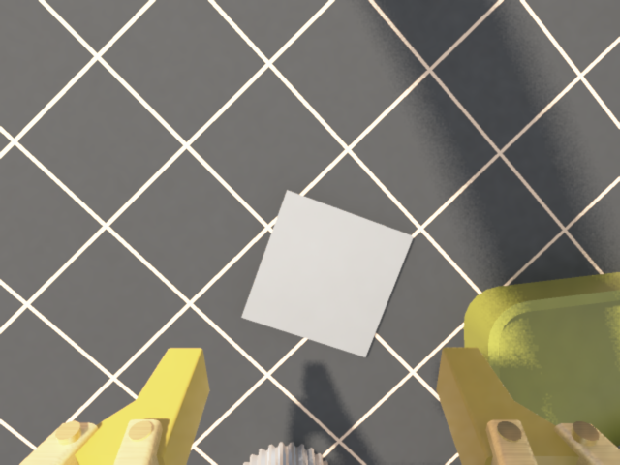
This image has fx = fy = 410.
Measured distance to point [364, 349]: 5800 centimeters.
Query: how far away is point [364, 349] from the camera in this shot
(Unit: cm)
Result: That 5800 centimeters doesn't fit this picture. I'd estimate 21.1 centimeters.
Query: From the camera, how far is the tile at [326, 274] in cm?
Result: approx. 20.4 centimeters
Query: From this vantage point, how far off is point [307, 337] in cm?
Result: approx. 20.8 centimeters
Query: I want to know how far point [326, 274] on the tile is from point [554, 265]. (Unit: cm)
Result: approx. 12.3 centimeters
